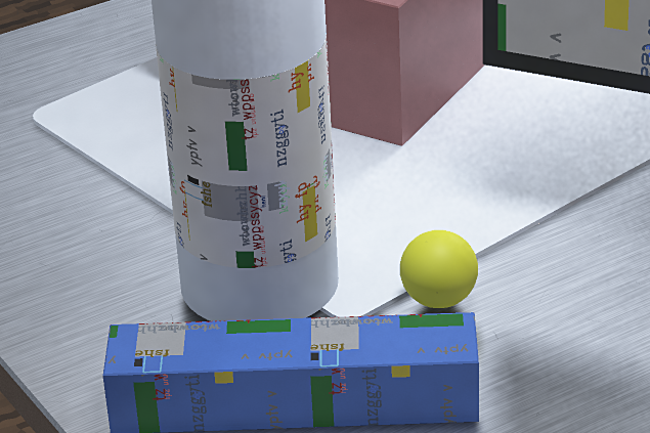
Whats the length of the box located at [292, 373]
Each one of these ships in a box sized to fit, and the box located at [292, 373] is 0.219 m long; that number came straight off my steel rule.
0.219 m

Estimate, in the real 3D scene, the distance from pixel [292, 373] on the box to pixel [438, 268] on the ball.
~0.135 m

